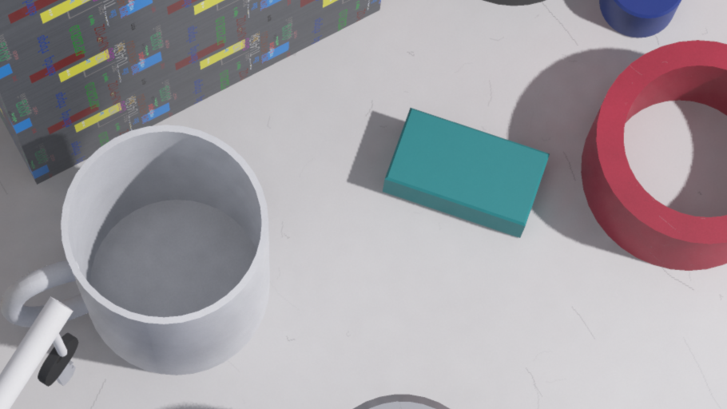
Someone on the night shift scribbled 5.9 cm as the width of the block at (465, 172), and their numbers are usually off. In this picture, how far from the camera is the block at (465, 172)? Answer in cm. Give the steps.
True size: about 4.3 cm
Endpoints: (450, 214), (479, 130)
Size in pixels = sqrt((479 - 450)^2 + (214 - 130)^2) = 89 px
Focal length: about 1920 px
Distance = focal length * true size / size in pixels = 1920 * 4.3 / 89 = 92.8 cm
